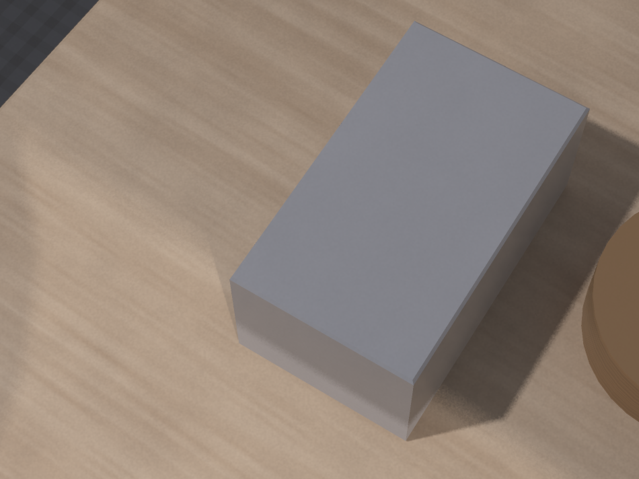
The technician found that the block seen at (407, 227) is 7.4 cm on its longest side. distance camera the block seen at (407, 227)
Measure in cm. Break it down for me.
True size = 7.4 cm (as stated)
Opposite edges: (304, 381), (503, 65)
Size in pixels = √((503 − 304)² + (381 − 65)²) = 373 px
Focal length ≈ 1470 px
Distance = focal length × true size ÷ size in pixels = 1470 × 7.4 ÷ 373 = 29.2 cm
